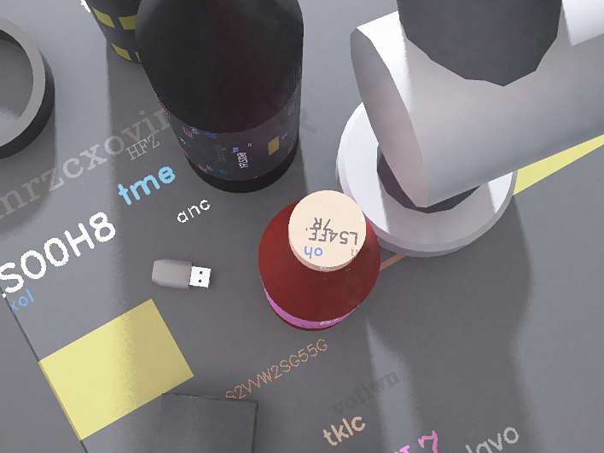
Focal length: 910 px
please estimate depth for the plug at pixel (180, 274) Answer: 57.4 cm.
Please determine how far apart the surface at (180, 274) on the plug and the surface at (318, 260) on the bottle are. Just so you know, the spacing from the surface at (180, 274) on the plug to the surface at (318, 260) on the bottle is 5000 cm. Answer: About 23.7 cm, going by the photo. Is 5000 cm a typo?
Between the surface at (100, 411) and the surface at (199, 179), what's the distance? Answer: 16 cm.
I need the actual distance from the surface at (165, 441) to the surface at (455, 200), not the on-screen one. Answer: 22 cm.
